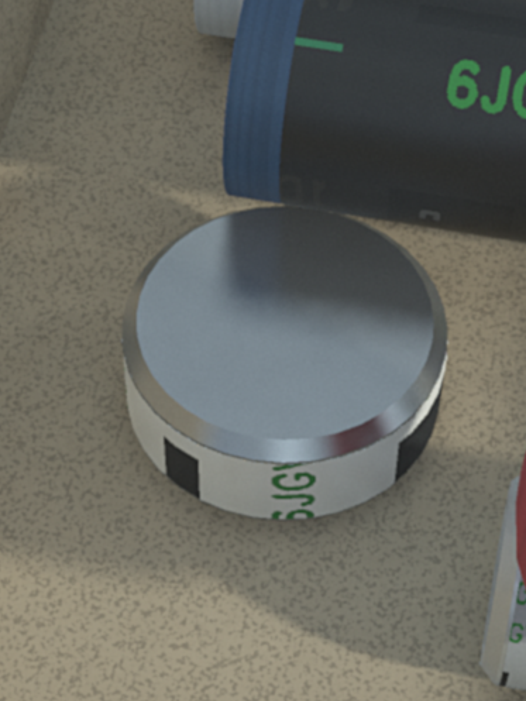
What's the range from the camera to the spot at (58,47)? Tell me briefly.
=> I'd estimate 60.6cm.
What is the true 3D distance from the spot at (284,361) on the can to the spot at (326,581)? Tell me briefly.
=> Estimated: 5.7cm.
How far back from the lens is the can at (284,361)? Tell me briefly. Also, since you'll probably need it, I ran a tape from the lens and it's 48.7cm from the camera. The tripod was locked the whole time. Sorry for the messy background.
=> It's 48.7cm away.
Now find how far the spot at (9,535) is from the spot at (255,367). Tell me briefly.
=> Straight line: 7.8cm.
